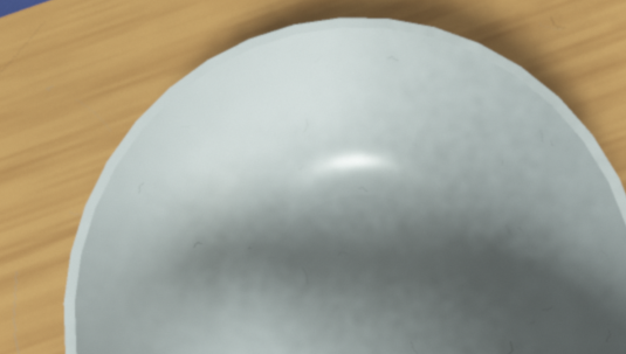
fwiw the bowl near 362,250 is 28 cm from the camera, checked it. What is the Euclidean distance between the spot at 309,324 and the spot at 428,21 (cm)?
Roughly 13.8 cm
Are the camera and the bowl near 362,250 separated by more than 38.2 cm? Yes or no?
No
